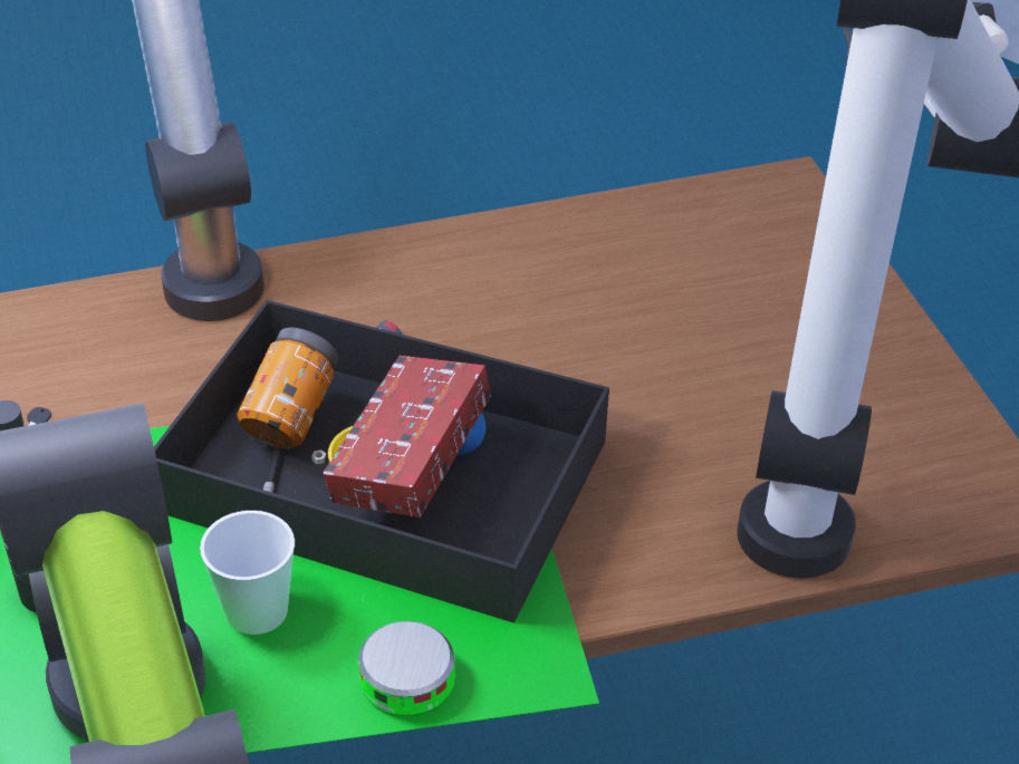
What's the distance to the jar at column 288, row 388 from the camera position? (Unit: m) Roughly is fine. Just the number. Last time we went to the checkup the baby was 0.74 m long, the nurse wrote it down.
1.6
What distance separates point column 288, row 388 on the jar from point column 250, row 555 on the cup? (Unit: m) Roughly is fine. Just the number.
0.2
